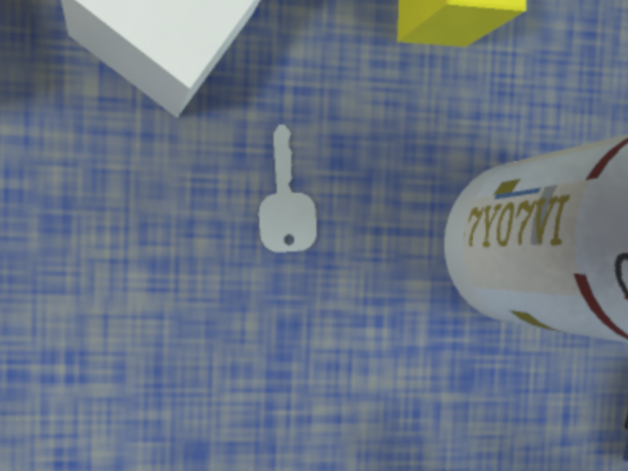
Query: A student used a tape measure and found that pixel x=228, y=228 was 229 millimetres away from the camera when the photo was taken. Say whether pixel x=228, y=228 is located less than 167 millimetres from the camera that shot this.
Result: no
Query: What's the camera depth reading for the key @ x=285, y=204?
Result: about 231 millimetres
